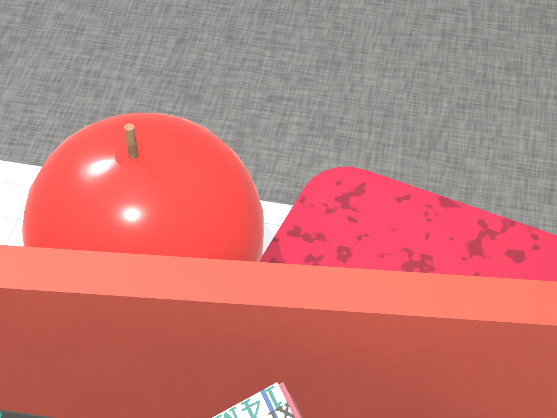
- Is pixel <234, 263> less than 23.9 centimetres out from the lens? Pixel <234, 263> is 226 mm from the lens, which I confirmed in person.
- yes
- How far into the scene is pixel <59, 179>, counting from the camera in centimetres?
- 26.4 centimetres
